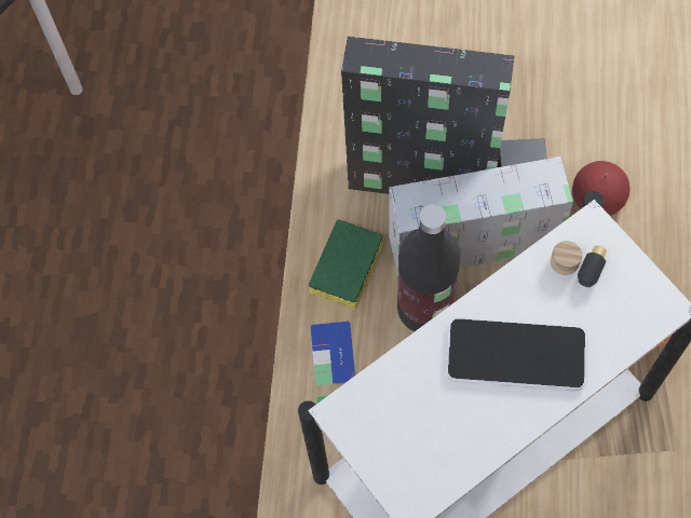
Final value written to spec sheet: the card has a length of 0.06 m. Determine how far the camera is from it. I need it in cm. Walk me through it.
Real size = 6.0 cm (your figure)
Edge pixels: (329, 322), (335, 383)
Size in pixels = √((335 - 329)² + (383 - 322)²) = 61 px
Focal length ≈ 1280 px
Depth = focal length × real size / size in pixels = 1280 × 6.0 / 61 = 125.9 cm
